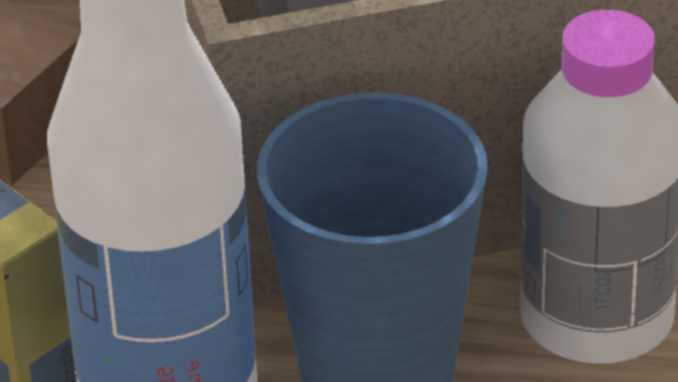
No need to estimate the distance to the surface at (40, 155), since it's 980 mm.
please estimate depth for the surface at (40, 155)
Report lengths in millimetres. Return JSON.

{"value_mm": 980}

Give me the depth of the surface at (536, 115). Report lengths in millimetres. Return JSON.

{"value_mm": 863}

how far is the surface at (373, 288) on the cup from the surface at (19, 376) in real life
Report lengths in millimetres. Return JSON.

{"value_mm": 114}

